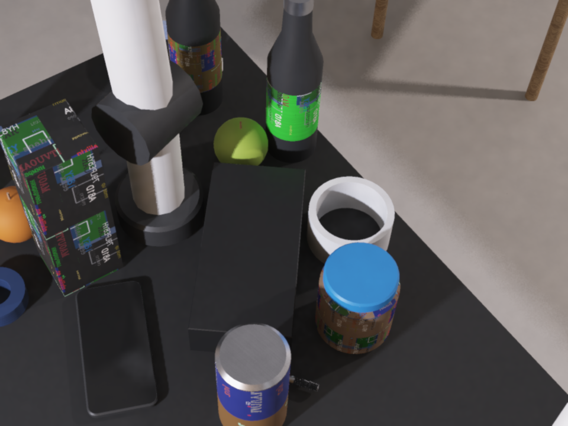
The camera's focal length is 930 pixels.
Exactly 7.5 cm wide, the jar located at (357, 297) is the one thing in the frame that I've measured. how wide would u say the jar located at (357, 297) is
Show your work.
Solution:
Actual size = 7.5 cm (your figure)
So the width is 7.5 cm.
